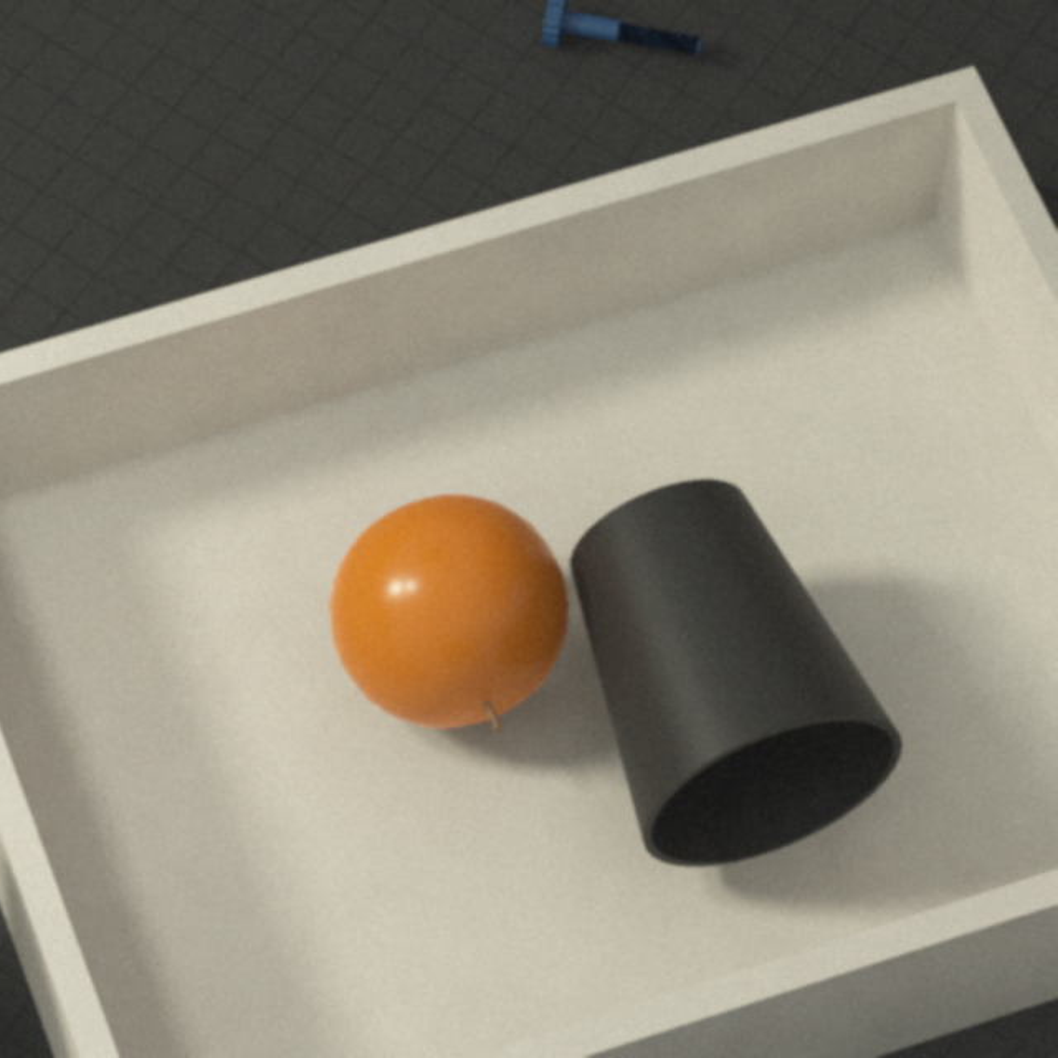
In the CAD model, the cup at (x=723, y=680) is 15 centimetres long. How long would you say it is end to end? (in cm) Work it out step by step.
Actual size ≈ 15.0 cm (as stated)
So the length is 15.0 cm.
